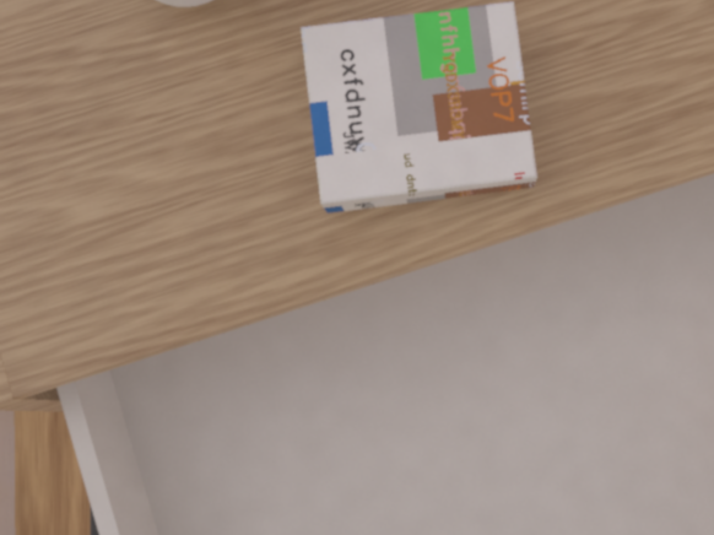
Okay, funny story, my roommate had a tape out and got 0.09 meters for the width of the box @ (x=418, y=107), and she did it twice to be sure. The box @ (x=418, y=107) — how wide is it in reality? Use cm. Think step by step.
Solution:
True span: about 9.0 cm (your figure)
No estimate is needed, so the answer is 9.0 cm.
